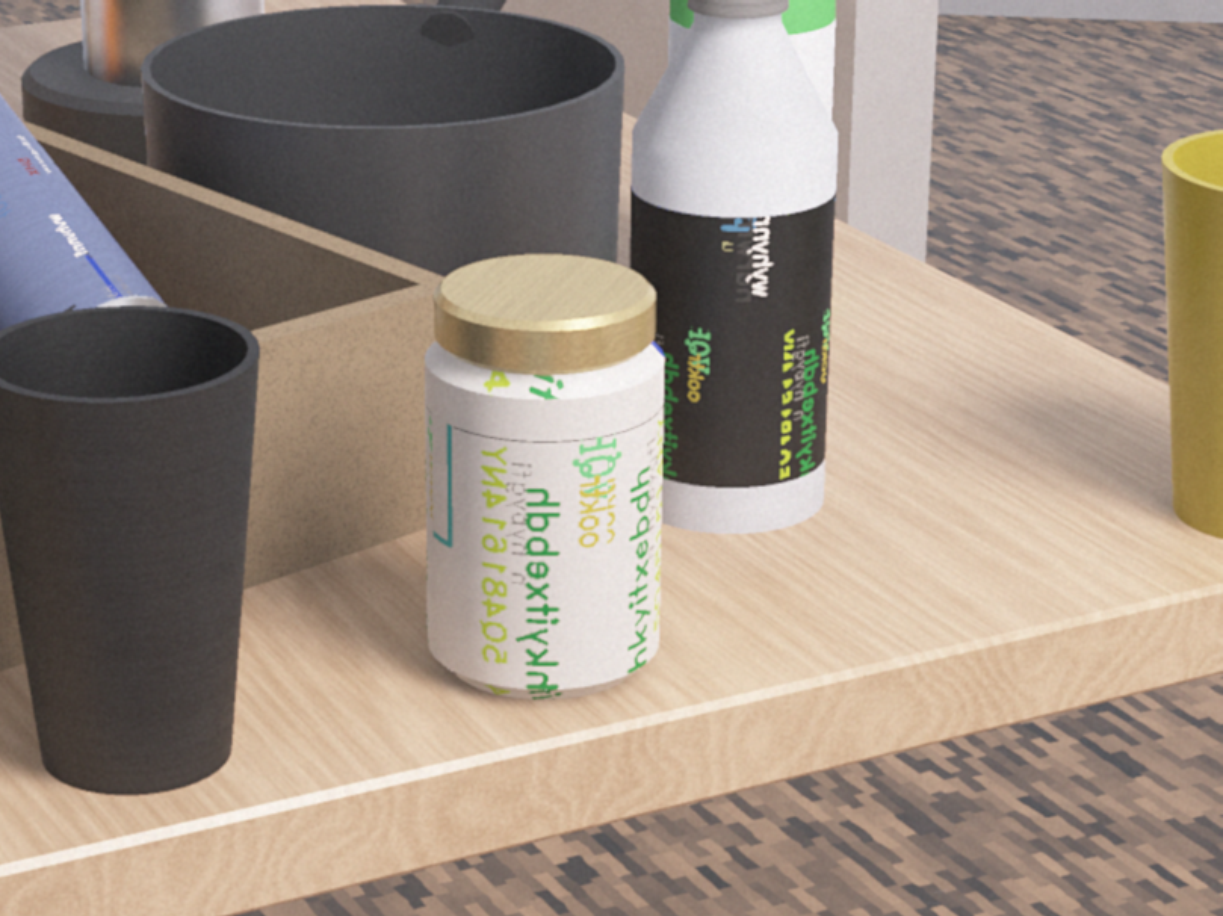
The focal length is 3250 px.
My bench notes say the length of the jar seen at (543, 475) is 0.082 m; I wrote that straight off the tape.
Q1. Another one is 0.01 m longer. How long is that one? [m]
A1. 0.092 m

